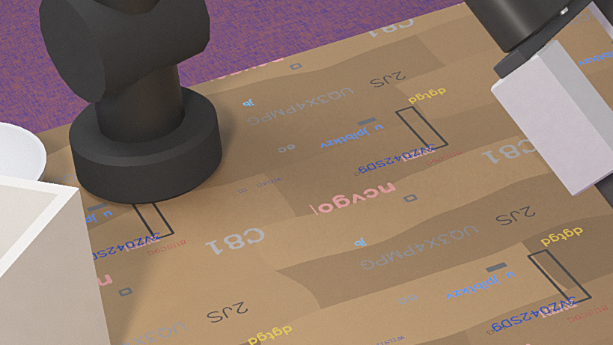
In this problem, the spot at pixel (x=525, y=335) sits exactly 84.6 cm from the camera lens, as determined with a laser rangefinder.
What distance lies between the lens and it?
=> 84.6 cm
